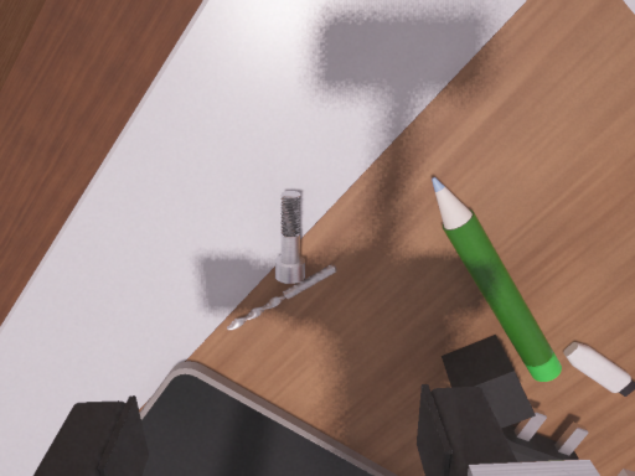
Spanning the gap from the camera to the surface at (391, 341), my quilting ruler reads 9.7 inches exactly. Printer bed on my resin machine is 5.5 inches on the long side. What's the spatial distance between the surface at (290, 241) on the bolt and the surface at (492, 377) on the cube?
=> 4.3 inches
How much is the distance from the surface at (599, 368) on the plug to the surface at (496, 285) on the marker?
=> 3.1 inches
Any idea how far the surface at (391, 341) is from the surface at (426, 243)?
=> 2.2 inches
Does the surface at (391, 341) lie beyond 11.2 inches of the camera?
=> no
